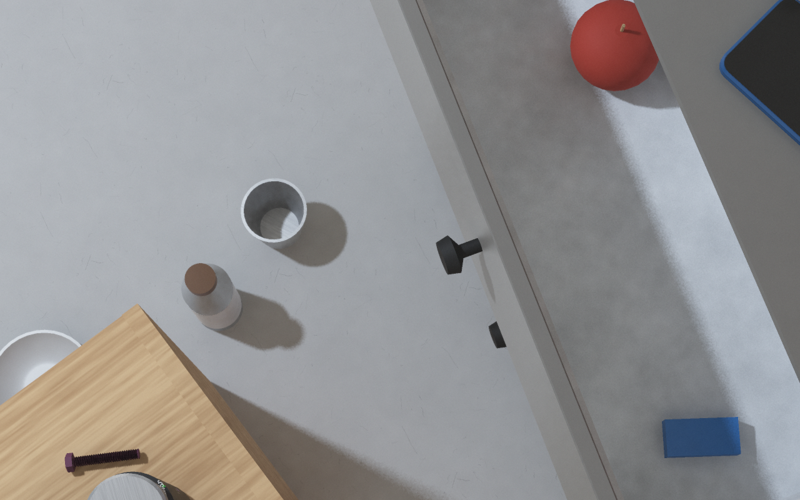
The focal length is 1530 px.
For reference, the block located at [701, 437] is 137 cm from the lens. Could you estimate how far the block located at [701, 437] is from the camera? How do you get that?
Distance ≈ 137.0 cm (as stated)
Answer: 137.0 cm
